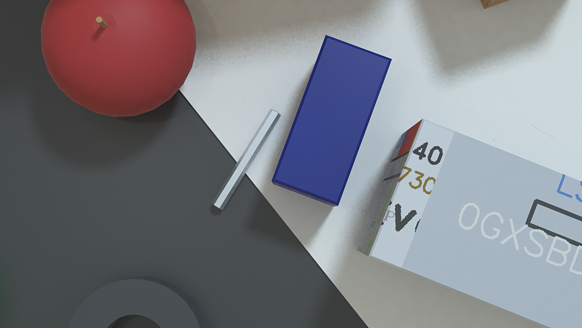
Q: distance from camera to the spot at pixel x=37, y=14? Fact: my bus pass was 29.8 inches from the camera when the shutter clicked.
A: 17 inches
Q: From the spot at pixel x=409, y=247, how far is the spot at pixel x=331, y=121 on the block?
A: 2.7 inches
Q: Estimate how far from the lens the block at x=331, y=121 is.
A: 15.2 inches
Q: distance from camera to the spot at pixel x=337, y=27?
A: 17 inches
